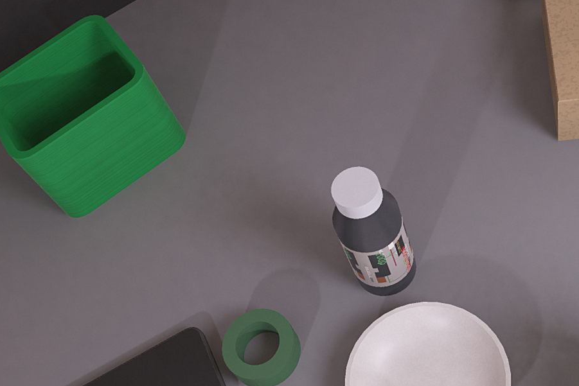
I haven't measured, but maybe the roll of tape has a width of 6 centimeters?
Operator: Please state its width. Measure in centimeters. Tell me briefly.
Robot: My estimate is 5.1 centimeters.
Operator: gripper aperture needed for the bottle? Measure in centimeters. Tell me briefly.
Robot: Something like 4.2 centimeters.
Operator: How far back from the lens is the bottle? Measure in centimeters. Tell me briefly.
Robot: It's about 50.2 centimeters away.
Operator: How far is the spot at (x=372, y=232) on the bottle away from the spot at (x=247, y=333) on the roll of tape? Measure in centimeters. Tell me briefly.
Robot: approx 13 centimeters
